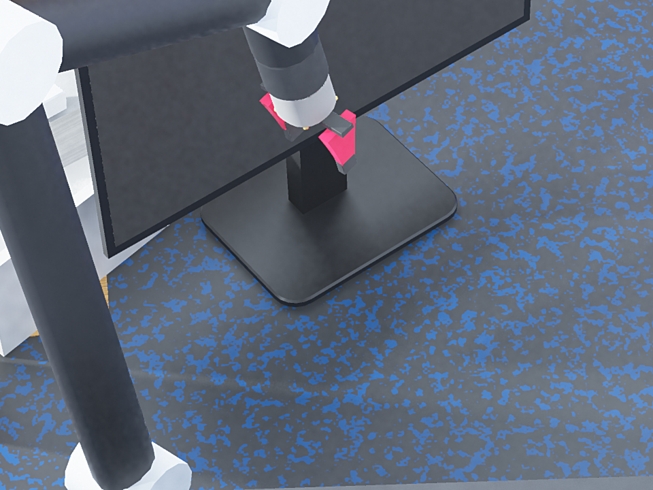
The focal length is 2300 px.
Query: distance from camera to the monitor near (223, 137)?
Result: 2.12 meters
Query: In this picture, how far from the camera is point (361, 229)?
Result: 2.28 meters
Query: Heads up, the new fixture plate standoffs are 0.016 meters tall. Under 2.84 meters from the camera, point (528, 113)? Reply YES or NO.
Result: YES
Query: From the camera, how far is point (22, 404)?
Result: 2.17 meters
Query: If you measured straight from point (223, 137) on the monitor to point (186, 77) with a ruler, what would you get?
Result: 0.1 meters
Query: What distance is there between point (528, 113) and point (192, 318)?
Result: 0.43 meters
